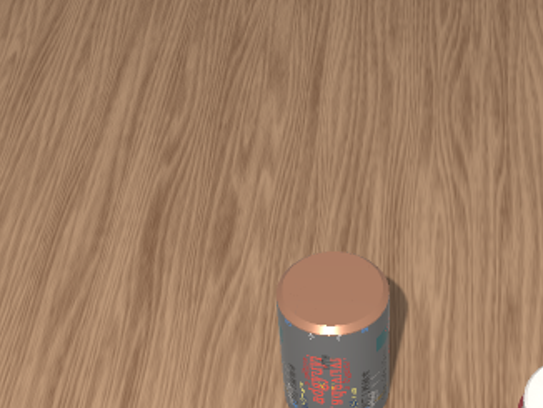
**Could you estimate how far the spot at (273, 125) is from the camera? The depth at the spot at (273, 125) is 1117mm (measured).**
Measured from the camera, the spot at (273, 125) is 1117mm away.

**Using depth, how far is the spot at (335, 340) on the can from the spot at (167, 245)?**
The straight-line distance between the spot at (335, 340) on the can and the spot at (167, 245) is 252mm.

